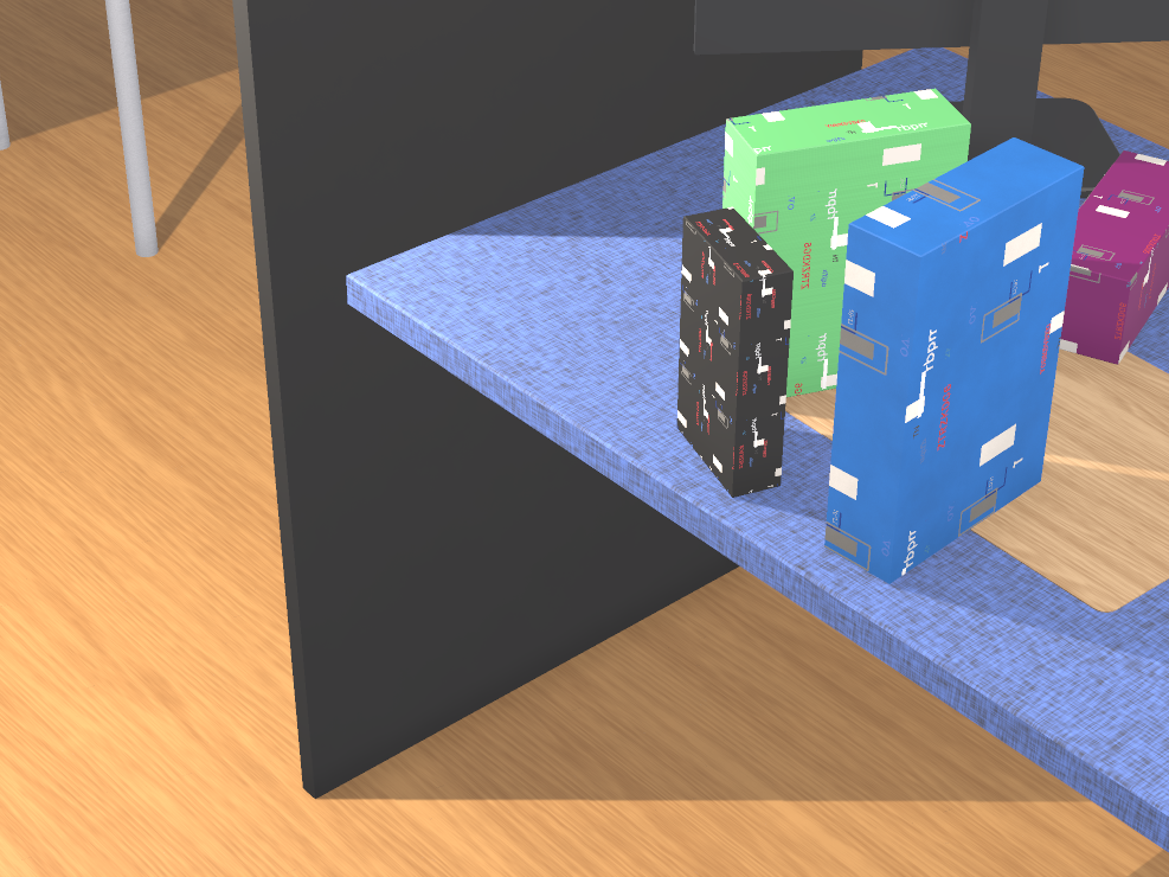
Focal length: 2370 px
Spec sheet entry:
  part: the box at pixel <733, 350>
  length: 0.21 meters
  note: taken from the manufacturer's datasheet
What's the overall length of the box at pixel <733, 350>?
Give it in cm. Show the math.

Real size = 21.0 cm (from the question)
There's nothing to calculate: the length is 21.0 cm.
